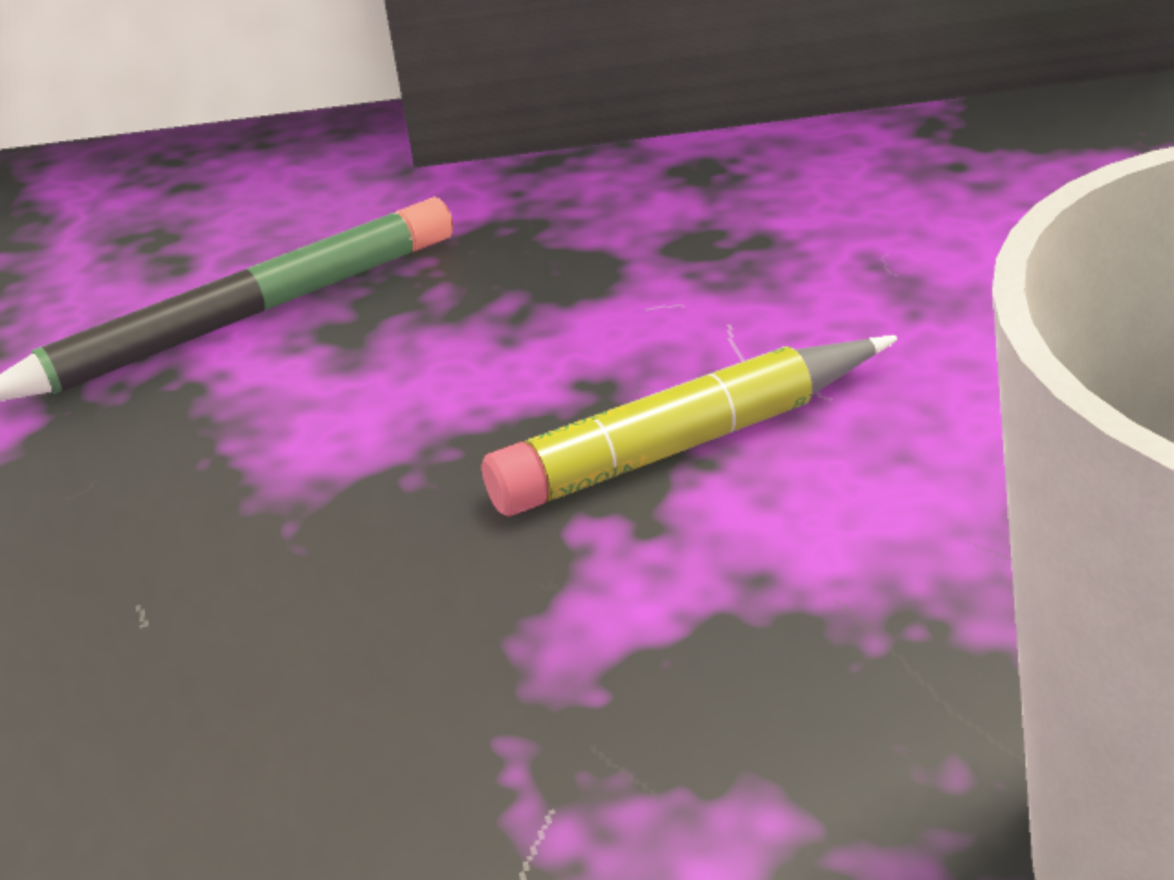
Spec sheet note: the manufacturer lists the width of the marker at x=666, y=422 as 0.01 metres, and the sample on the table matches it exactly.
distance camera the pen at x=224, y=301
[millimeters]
283 millimeters from the camera.

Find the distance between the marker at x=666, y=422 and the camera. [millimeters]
The depth is 232 millimeters.

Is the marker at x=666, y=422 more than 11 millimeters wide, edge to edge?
no

